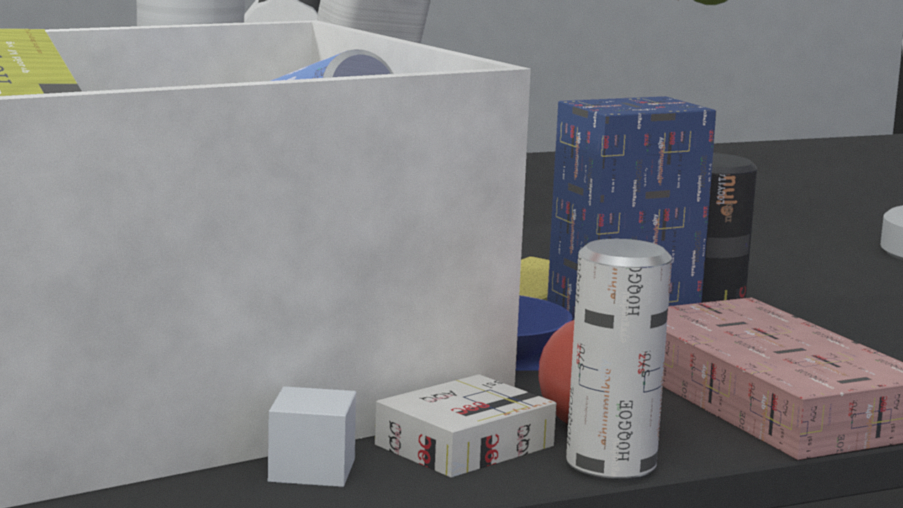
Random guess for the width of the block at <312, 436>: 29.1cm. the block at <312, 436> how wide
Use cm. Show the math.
Depth ≈ 96.8 cm
Opposite edges: (269, 433), (354, 439)
Size in the image = √((354 − 269)² + (439 − 433)²) = 85 px
Focal length ≈ 1710 px
Real size = depth × size in the image / focal length = 96.8 × 85 / 1710 = 4.8 cm
